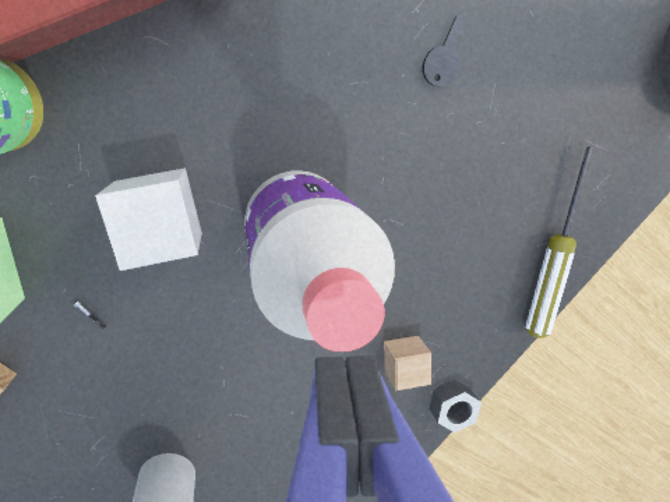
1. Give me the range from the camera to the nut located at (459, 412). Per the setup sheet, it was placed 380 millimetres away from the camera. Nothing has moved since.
380 millimetres
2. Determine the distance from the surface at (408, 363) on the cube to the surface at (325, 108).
Approx. 182 millimetres
